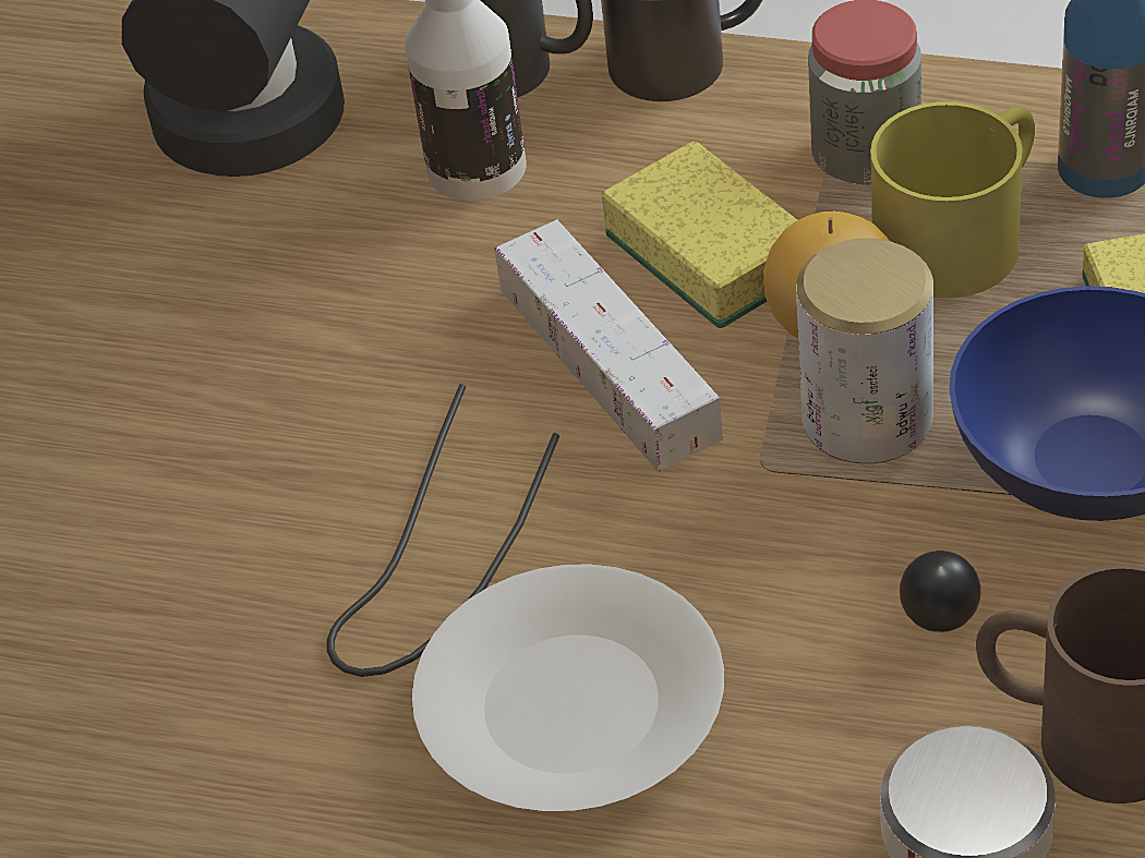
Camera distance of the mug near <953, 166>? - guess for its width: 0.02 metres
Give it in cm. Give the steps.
Physical size: about 8.6 cm
Opposite edges: (872, 194), (1020, 205)
Size in pixels = sqrt((1020 - 872)^2 + (205 - 194)^2) = 148 px
Focal length: about 2750 px
Depth = focal length * physical size / size in pixels = 2750 * 8.6 / 148 = 159.8 cm
